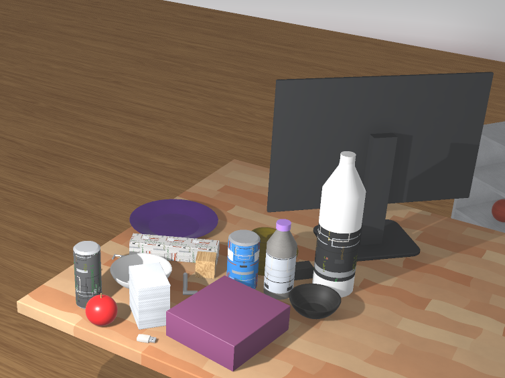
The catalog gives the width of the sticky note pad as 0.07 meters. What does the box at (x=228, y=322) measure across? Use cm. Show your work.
Depth ≈ 155.4 cm
Edge pixels: (187, 298), (269, 343)
Span in pixels = √((269 - 187)² + (343 - 298)²) = 94 px
Focal length ≈ 810 px
Physical span = depth × span in pixels / focal length = 155.4 × 94 / 810 = 18.0 cm
